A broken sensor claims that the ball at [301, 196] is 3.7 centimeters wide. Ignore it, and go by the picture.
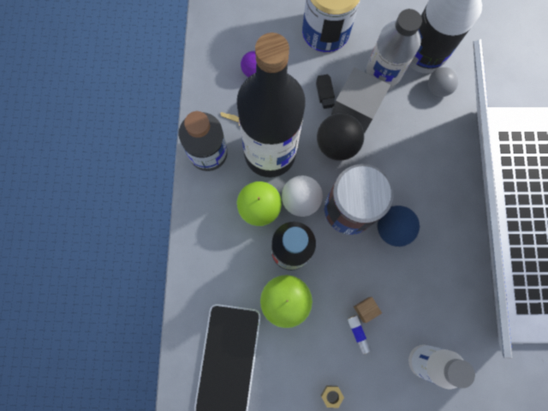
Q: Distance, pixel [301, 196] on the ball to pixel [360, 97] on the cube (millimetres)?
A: 164
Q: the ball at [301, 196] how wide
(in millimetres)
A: 54
